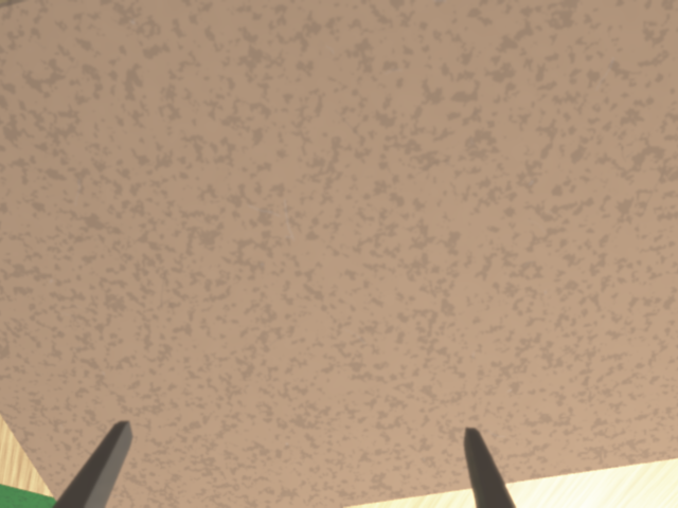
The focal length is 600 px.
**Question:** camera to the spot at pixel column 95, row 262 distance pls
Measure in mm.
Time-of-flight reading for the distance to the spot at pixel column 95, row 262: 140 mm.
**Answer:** 140 mm

